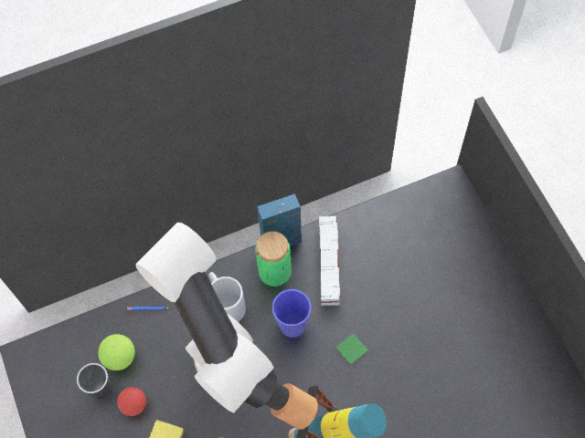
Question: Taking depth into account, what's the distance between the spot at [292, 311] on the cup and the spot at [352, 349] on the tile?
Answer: 0.16 meters

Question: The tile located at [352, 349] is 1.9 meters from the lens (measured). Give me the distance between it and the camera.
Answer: 1.9 meters

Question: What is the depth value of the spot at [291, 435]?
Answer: 1.7 meters

